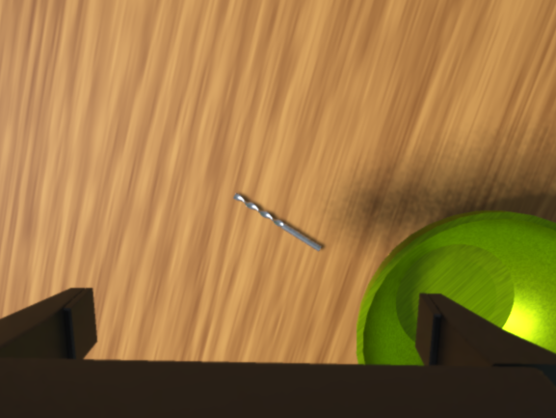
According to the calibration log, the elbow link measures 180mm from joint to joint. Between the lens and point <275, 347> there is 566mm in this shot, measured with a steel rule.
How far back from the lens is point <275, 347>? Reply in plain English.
It's 566mm away.
